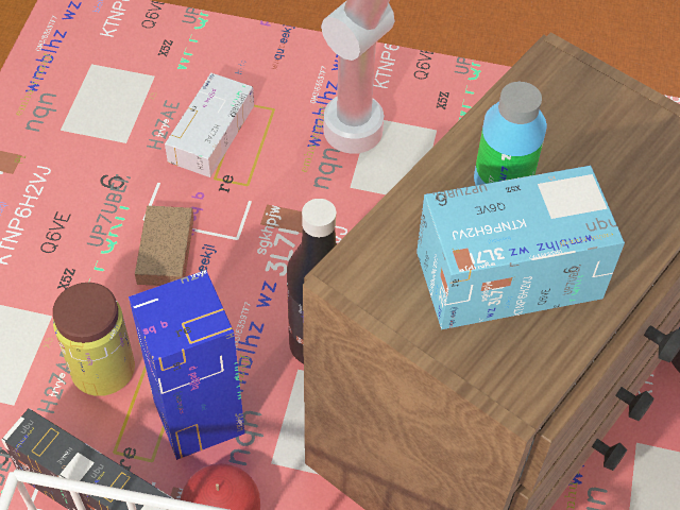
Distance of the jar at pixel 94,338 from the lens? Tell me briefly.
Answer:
The camera is separated from the jar at pixel 94,338 by 110.4 centimeters.
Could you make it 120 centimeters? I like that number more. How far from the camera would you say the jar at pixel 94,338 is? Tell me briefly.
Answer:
Seen from the camera, the jar at pixel 94,338 lies at a depth of 110.4 centimeters.
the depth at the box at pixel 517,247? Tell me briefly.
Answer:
Along the camera's viewing axis, the box at pixel 517,247 is 82.2 centimeters out.
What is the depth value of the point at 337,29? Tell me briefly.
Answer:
The point at 337,29 sits 122.6 centimeters from the camera.
